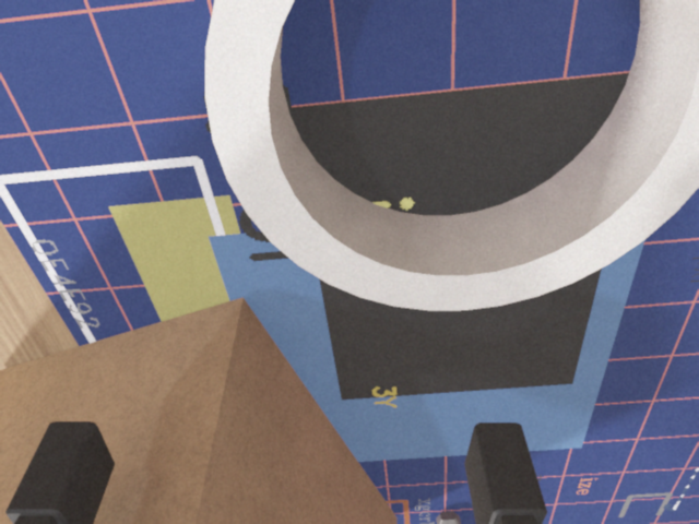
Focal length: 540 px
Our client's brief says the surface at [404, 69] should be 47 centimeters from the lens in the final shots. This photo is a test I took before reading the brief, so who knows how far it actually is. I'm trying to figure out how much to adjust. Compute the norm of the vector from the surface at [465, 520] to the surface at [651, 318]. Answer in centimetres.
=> 13.7 centimeters
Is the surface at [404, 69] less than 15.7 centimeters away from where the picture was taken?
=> yes
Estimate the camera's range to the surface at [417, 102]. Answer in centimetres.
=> 12.2 centimeters
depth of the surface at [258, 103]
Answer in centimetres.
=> 9.7 centimeters
